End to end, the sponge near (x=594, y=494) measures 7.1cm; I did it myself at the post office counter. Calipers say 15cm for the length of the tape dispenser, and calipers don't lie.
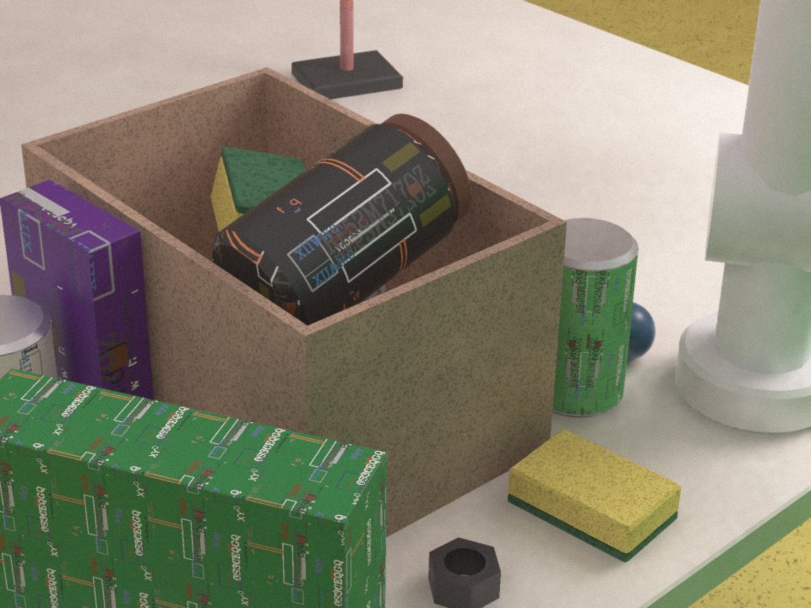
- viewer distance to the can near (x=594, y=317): 78.5cm
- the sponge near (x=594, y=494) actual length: 7.1cm
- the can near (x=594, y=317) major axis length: 9.7cm
